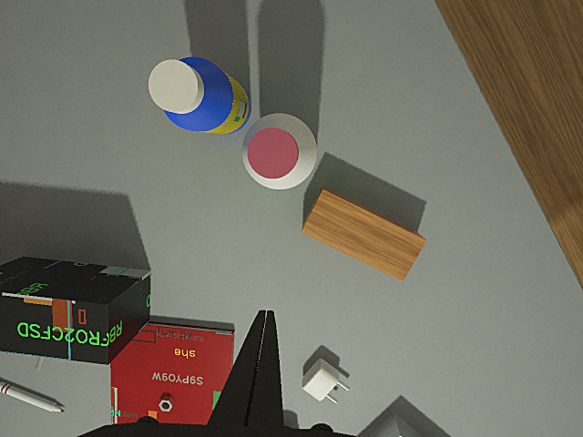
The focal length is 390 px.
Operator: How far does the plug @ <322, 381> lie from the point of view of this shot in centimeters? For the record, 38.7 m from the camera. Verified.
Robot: I think there's been a mix-up: it looks like 38.7 centimetres, not 38.7 m.
